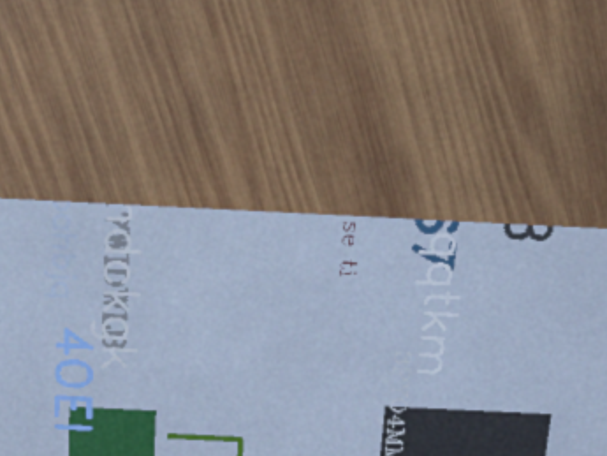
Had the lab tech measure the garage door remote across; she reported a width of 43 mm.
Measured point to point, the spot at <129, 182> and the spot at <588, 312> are 136 mm apart.
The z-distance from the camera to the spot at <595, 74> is 215 mm.
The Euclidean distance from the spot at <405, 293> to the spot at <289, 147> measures 53 mm.
